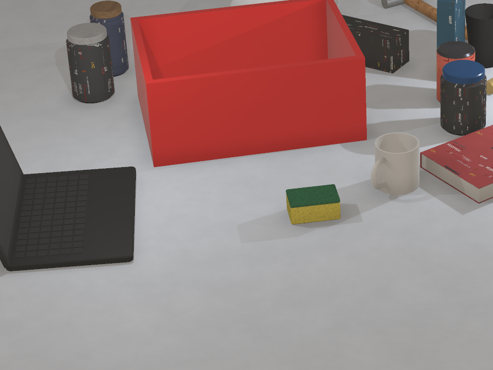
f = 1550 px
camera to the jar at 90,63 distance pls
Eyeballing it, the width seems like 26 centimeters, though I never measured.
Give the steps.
Physical size ≈ 8.2 cm
Endpoints: (68, 65), (111, 60)
Size in pixels = √((111 − 68)² + (65 − 60)²) = 43 px
Distance = focal length × physical size ÷ size in pixels = 1550 × 8.2 ÷ 43 = 295.6 cm
